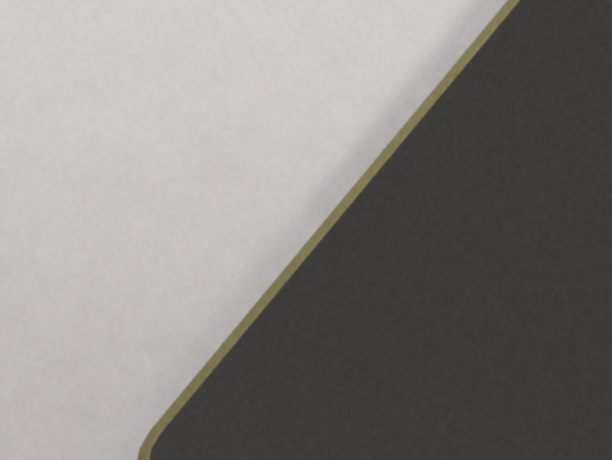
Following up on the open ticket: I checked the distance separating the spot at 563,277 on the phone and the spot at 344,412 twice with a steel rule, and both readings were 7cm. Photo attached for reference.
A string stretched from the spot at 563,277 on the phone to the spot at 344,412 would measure 7cm.
